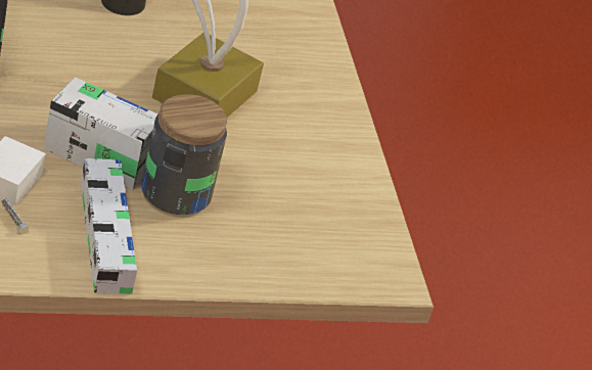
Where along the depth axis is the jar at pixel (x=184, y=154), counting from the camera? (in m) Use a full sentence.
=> The camera depth at the jar at pixel (x=184, y=154) is 2.2 meters.
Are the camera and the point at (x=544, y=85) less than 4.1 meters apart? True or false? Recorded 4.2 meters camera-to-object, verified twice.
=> false
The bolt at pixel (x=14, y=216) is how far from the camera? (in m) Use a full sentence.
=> The camera depth at the bolt at pixel (x=14, y=216) is 2.2 meters.
